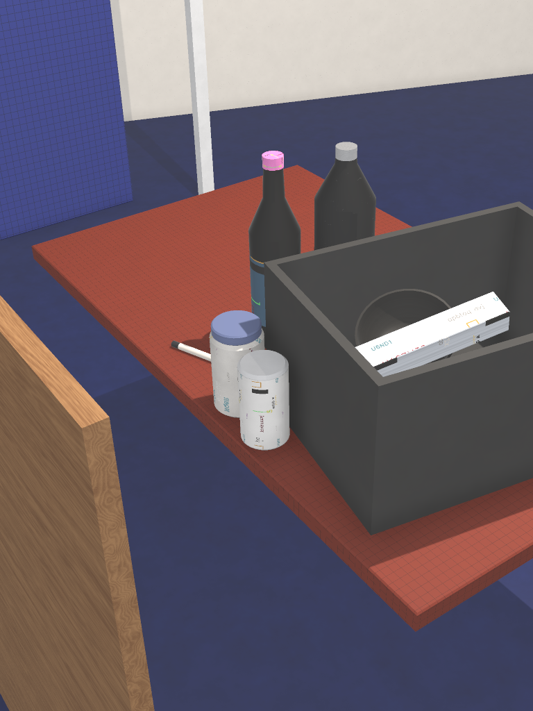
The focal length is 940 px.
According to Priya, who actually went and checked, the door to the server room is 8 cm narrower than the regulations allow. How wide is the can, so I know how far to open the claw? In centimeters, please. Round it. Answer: 6 cm.
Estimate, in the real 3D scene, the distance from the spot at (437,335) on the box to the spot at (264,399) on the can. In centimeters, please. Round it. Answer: 23 cm.
